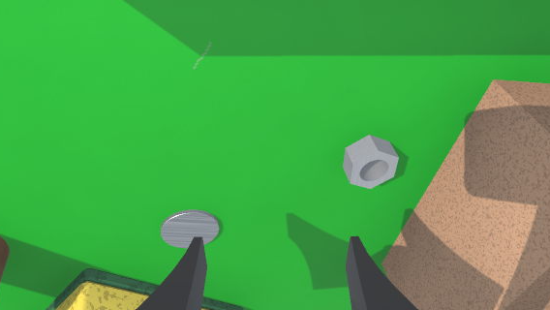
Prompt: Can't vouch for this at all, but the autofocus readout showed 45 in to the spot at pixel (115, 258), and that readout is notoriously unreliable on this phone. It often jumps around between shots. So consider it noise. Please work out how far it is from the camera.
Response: 8 in

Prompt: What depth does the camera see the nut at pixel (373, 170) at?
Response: 7 in

